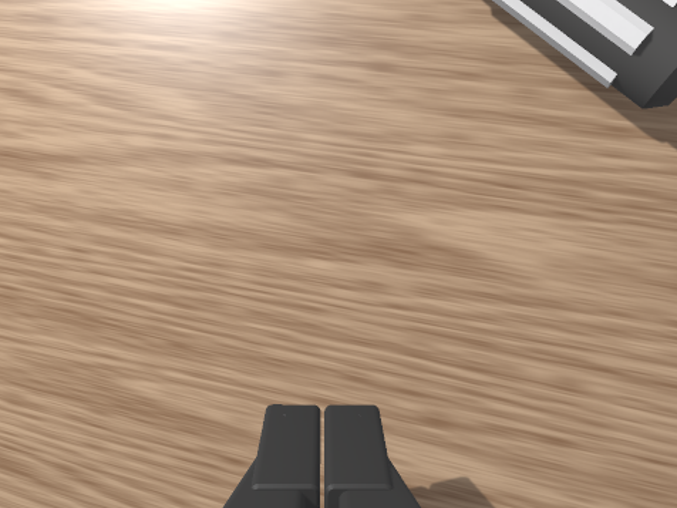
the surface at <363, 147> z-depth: 15 cm
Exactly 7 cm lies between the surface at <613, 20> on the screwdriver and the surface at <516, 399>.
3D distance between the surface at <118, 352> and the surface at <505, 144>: 10 cm
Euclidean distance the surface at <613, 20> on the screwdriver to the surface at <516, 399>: 7 cm
